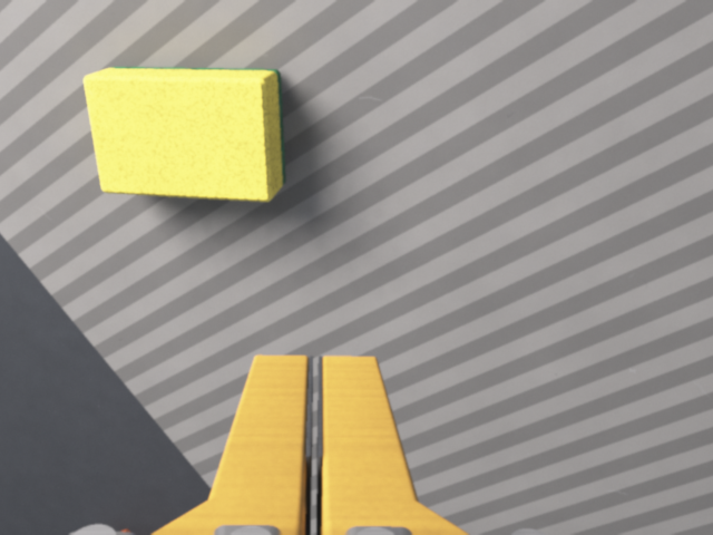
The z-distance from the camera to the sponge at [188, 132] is 14.4 inches.
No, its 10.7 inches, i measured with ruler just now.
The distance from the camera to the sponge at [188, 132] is 10.7 inches.
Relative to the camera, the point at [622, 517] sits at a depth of 13.5 inches.
